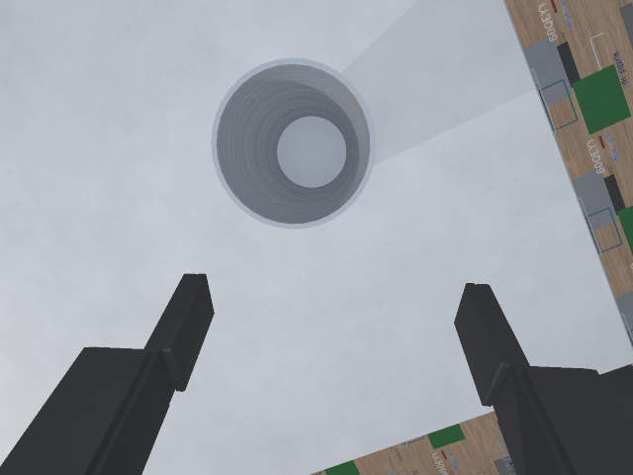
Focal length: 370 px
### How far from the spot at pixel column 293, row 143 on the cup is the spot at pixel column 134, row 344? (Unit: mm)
The Euclidean distance from the spot at pixel column 293, row 143 on the cup to the spot at pixel column 134, row 344 measures 244 mm.

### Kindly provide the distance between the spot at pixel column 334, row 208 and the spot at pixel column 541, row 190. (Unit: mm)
The straight-line distance between the spot at pixel column 334, row 208 and the spot at pixel column 541, row 190 is 190 mm.

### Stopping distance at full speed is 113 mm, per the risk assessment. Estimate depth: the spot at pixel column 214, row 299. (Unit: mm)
The spot at pixel column 214, row 299 sits 339 mm from the camera.

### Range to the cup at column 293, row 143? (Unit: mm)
The cup at column 293, row 143 sits 301 mm from the camera.

